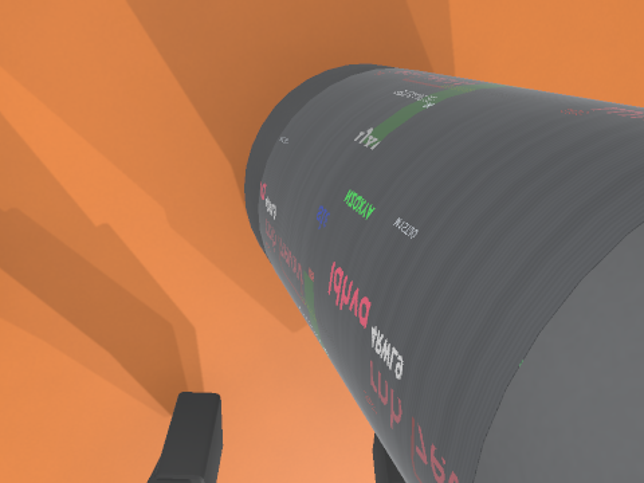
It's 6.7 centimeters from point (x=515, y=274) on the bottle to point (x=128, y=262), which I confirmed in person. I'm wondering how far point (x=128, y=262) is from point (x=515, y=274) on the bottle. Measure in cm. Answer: 6.7
